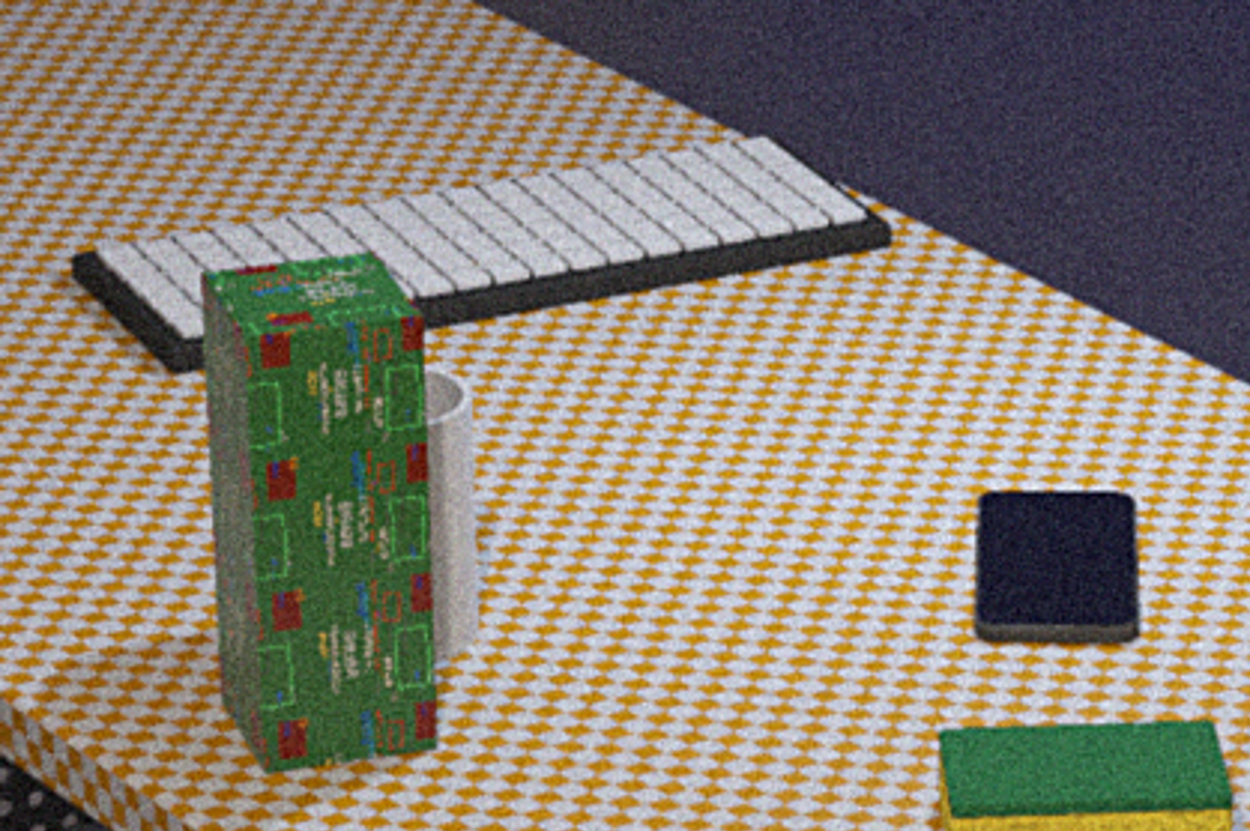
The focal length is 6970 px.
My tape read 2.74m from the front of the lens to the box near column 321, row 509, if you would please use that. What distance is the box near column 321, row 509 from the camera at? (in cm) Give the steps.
Depth = 274.0 cm (given)
No estimate is needed, so the answer is 274.0 cm.
